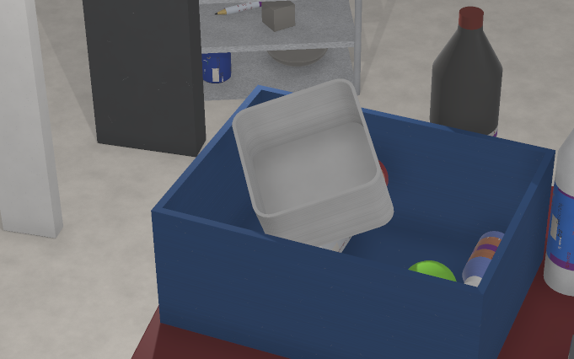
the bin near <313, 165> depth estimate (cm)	181
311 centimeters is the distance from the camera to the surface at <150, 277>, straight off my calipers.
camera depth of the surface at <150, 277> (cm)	311
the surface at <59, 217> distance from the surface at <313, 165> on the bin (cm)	151
